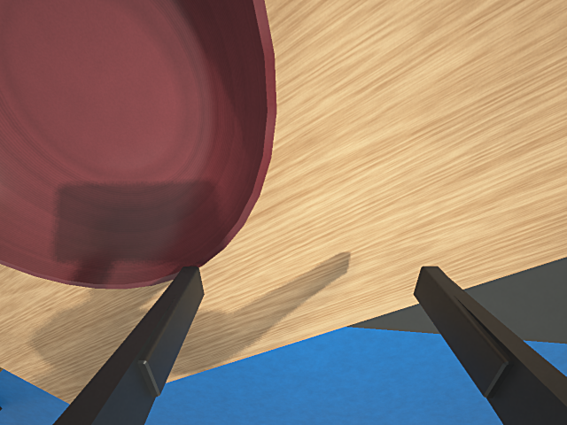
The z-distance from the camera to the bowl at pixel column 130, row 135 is 11.5 cm.
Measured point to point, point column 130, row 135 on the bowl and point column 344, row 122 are 10.7 cm apart.
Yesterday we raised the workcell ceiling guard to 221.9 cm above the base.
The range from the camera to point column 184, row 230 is 11.6 cm.
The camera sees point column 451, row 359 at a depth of 117.8 cm.
